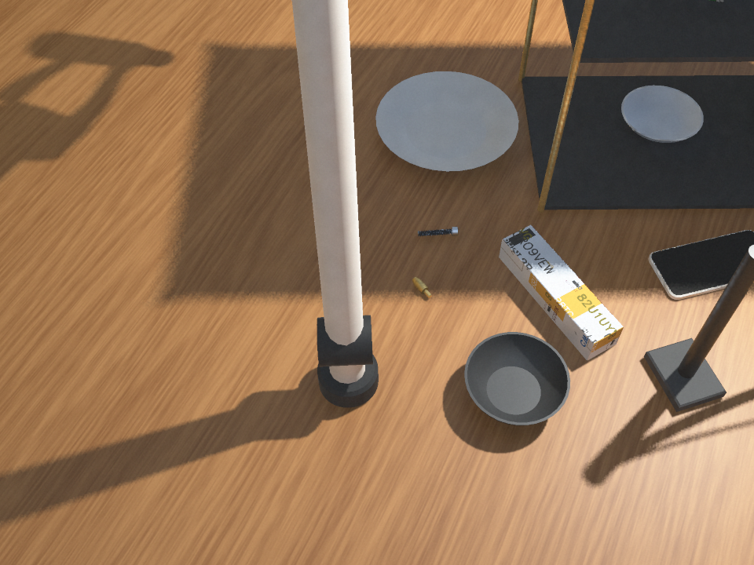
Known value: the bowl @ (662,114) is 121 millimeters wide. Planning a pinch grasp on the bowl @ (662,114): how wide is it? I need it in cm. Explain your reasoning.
Real span: about 12.1 cm (your figure)
There's nothing to calculate: the width is 12.1 cm.
